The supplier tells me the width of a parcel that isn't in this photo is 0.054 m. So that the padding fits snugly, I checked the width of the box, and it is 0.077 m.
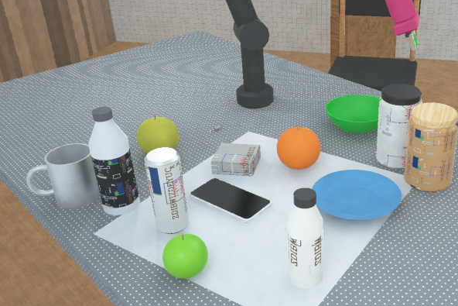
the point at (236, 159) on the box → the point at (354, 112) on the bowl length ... 0.302 m
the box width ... 0.077 m
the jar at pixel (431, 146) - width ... 0.071 m
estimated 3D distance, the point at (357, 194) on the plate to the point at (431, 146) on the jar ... 0.136 m
